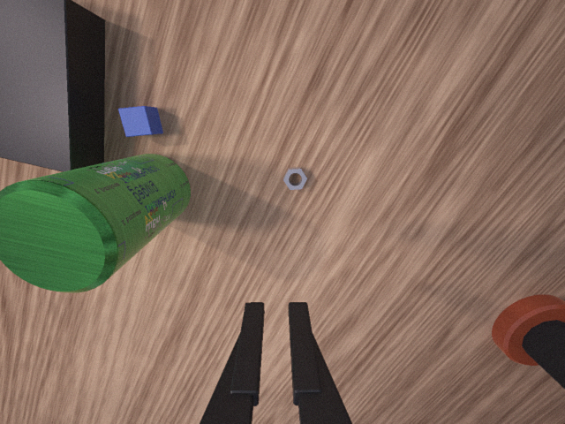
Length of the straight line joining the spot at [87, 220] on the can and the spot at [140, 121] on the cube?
Roughly 4.4 inches
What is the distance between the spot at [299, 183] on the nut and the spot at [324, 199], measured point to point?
Roughly 1.3 inches
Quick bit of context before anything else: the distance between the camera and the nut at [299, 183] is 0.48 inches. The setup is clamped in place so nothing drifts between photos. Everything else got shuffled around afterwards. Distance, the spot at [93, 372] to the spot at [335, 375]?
Roughly 12.6 inches
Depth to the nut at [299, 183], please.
0.48 inches can't be right. It looks like about 9.2 inches.
